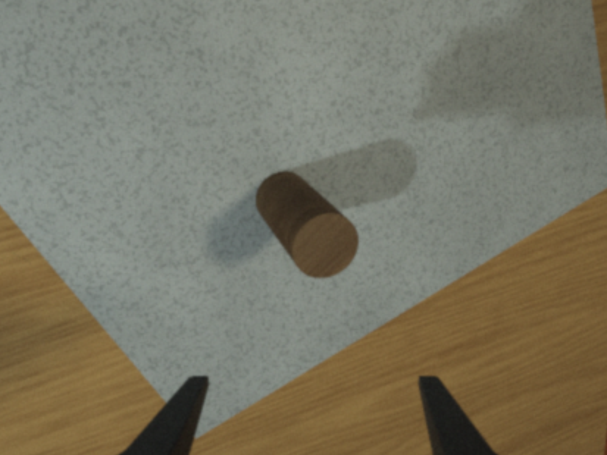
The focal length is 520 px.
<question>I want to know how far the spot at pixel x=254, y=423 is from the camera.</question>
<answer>Roughly 16.2 in.</answer>
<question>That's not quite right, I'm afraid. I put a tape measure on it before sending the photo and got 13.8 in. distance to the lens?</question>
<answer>13.8 in.</answer>
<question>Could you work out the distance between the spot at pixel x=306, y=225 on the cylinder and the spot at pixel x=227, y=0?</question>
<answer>4.6 in</answer>
